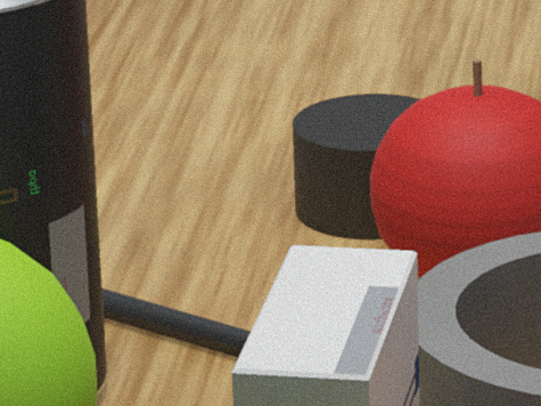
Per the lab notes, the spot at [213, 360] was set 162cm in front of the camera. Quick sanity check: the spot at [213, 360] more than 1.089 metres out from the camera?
yep

